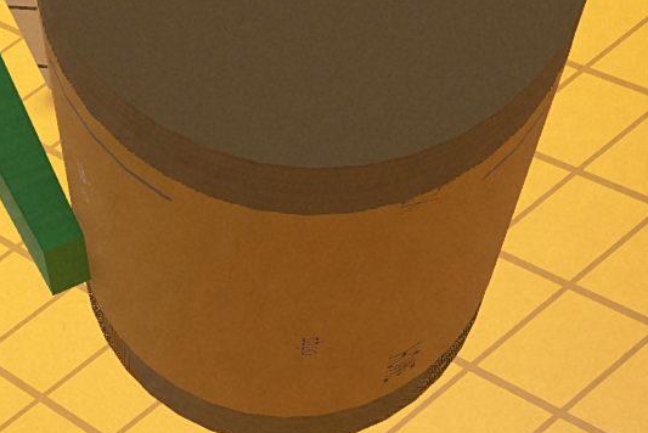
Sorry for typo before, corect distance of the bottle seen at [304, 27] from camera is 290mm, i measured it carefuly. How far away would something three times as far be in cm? 87 cm
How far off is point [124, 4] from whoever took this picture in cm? 29 cm
